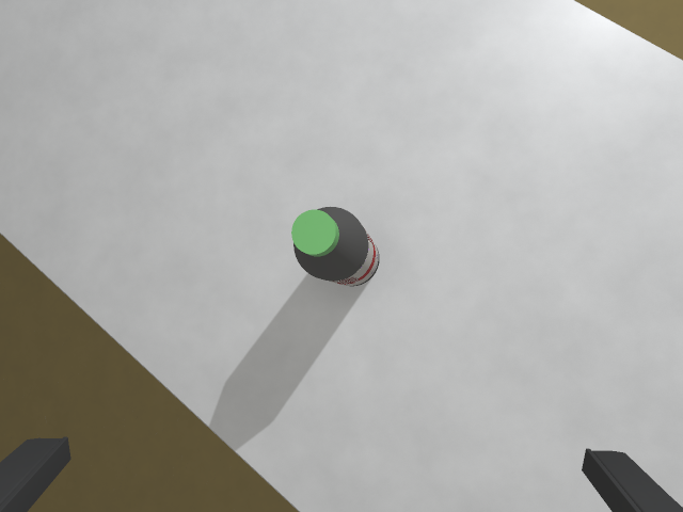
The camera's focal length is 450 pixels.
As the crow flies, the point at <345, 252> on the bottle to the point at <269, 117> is 252 mm.
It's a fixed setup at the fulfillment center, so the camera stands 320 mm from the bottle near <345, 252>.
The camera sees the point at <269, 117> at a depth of 500 mm.
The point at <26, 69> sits 562 mm from the camera.
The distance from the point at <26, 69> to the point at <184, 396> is 454 mm.
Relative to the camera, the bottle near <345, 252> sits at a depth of 320 mm.
